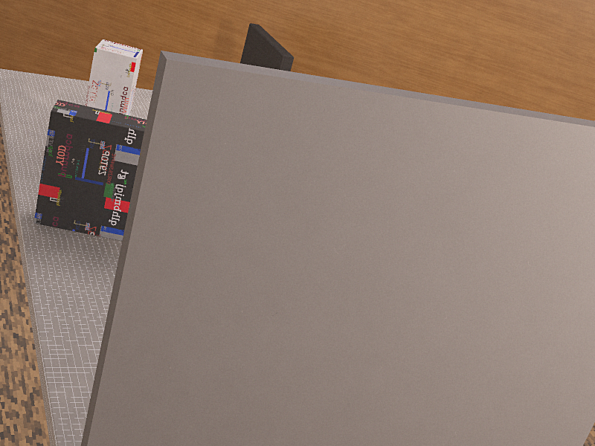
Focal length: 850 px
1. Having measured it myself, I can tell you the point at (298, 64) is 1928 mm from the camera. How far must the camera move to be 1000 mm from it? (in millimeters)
928 mm
